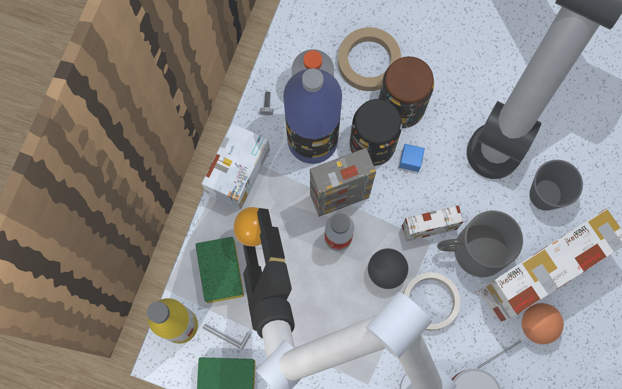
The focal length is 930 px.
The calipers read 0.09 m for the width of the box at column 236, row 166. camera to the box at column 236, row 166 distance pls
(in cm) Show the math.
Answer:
Real span: about 9.0 cm (as stated)
Edge pixels: (215, 155), (257, 175)
Span in the image = sqrt((257 - 215)^2 + (175 - 155)^2) = 47 px
Depth = focal length * real span / span in the image = 930 * 9.0 / 47 = 178.1 cm
